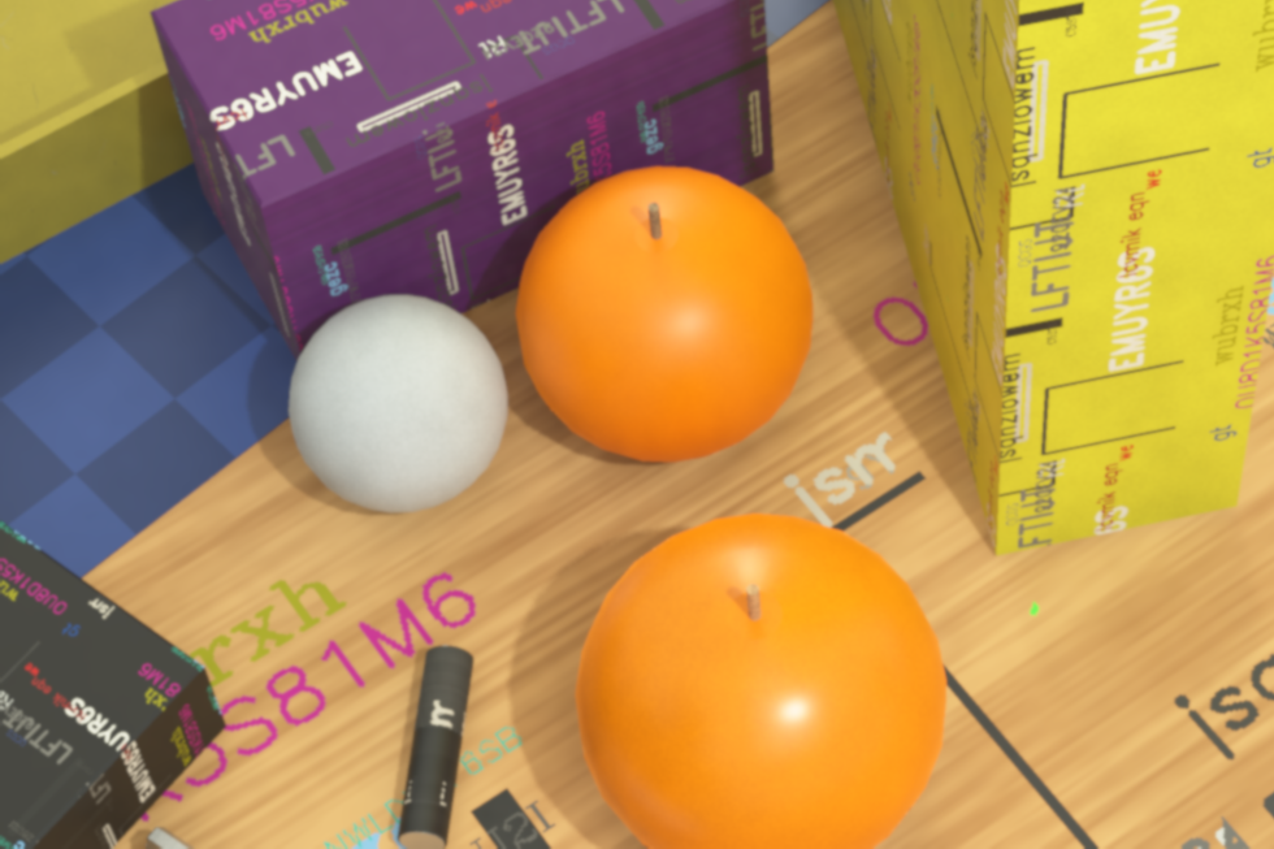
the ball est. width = 47 millimetres
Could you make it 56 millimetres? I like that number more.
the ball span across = 47 millimetres
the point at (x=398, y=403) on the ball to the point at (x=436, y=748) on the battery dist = 73 millimetres
